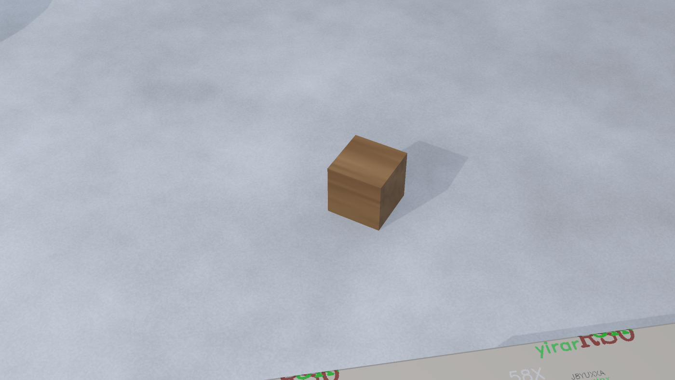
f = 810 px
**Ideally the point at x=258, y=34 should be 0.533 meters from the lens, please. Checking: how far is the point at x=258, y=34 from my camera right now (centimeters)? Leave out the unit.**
40.4

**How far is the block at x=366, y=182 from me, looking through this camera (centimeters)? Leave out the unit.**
29.4

